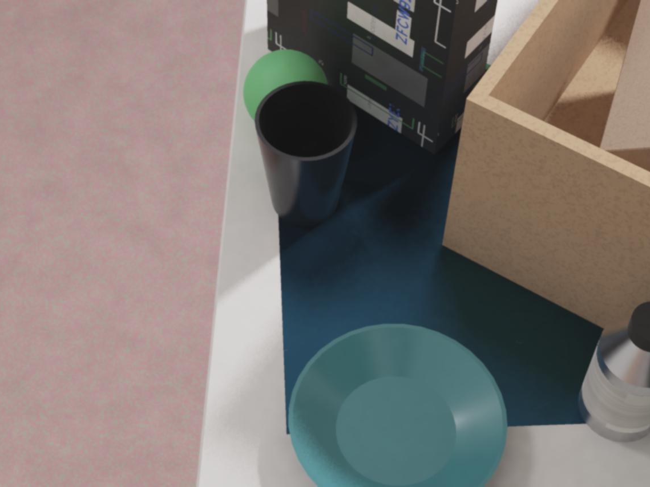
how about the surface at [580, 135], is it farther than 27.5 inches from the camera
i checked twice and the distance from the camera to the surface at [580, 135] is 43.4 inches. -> Yes.
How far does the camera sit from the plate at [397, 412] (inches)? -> 37.8
